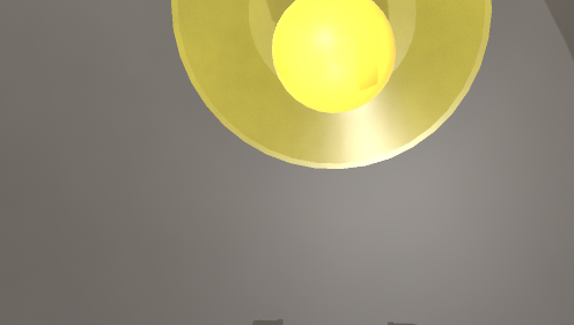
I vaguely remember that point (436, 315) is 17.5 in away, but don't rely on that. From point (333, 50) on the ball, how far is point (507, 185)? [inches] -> 5.6 in.
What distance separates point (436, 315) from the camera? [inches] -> 13.1 in.
